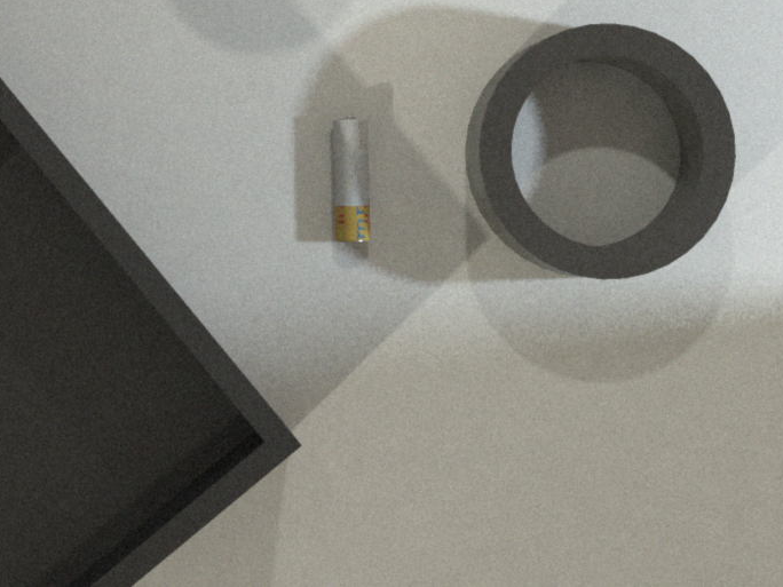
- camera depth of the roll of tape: 1.144 m
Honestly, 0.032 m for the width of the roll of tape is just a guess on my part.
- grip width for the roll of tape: 0.105 m
